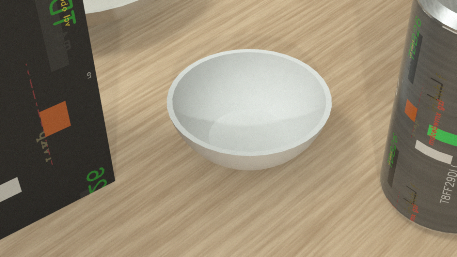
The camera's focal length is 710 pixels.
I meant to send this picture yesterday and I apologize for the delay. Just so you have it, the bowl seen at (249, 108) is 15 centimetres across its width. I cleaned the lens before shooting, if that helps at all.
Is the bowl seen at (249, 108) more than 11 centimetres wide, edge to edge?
yes

